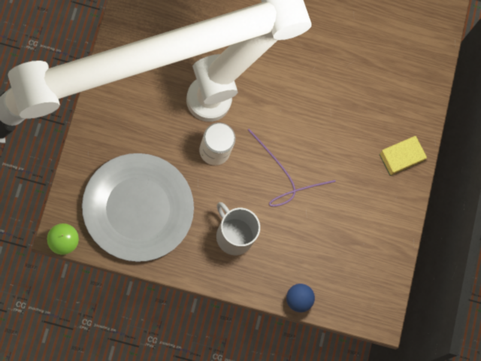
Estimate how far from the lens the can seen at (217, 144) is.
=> 2.71 m
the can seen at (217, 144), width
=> 0.07 m
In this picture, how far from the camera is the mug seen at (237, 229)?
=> 2.77 m
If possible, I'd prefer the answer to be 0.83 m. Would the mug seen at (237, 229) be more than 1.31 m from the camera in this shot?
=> Yep
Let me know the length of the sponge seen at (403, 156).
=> 0.1 m
